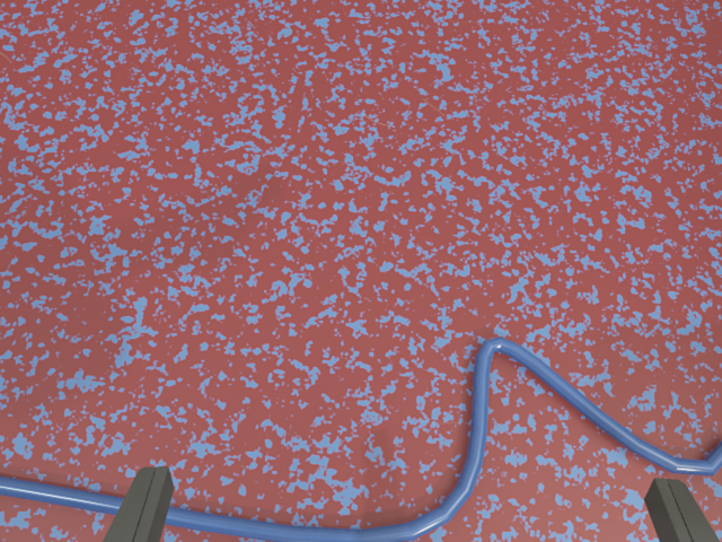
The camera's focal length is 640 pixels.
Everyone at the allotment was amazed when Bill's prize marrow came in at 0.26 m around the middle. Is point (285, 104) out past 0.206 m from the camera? yep
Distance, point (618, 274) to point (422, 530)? Estimated: 0.125 m.
